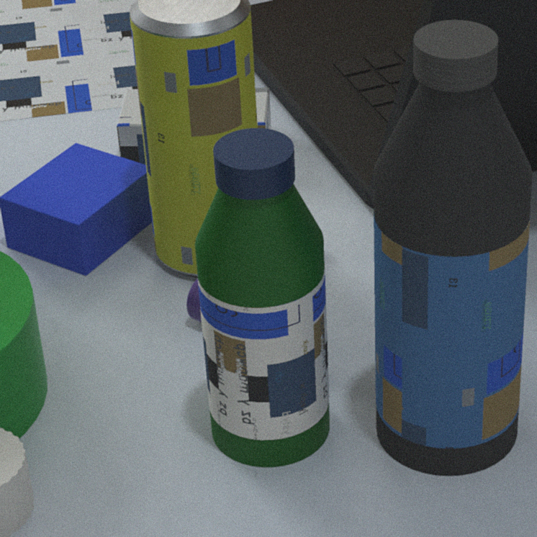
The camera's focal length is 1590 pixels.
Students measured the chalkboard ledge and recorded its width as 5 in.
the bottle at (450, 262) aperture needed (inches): 2
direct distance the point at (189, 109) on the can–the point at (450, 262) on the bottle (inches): 7
